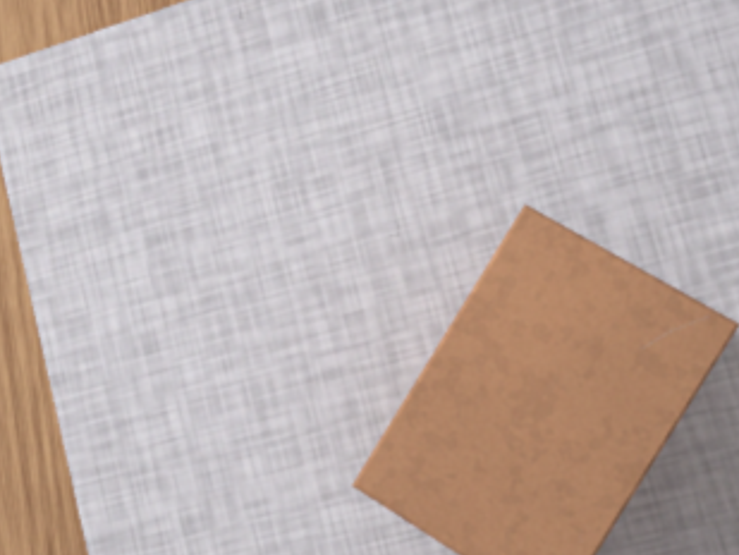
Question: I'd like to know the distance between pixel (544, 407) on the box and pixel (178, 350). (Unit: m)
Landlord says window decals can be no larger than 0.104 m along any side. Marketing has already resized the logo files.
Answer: 0.091 m

